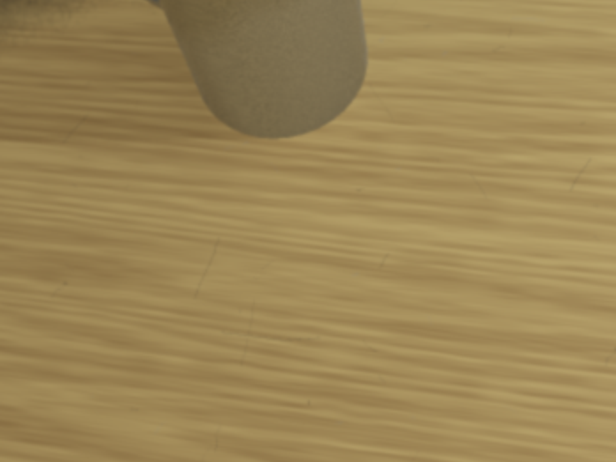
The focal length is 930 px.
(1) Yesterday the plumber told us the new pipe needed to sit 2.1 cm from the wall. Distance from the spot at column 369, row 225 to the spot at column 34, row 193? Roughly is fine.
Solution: 14 cm
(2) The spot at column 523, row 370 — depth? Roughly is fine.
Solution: 34 cm
